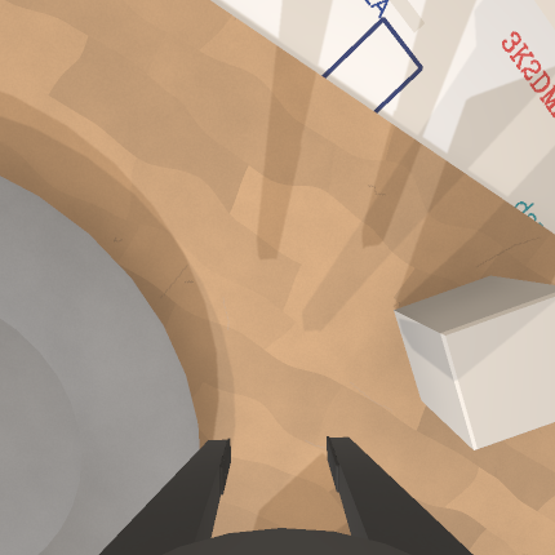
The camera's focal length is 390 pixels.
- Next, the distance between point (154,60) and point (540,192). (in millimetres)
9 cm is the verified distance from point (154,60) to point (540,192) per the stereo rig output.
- 90 mm
